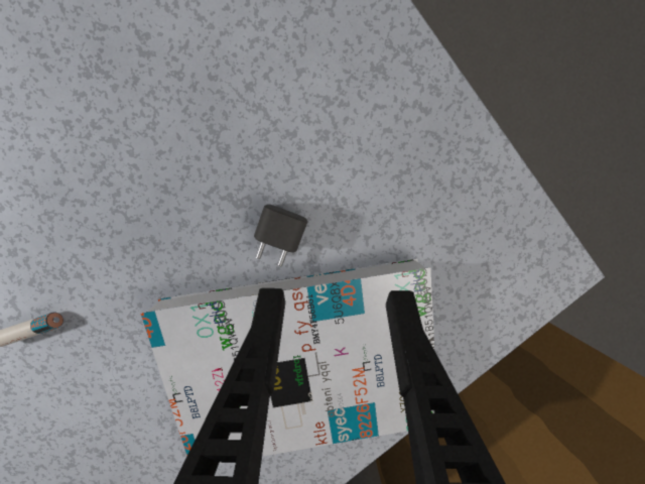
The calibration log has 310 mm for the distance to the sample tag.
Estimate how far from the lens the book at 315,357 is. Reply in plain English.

Depth: 230 mm.

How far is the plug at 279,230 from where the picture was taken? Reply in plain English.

Estimated at 205 mm.

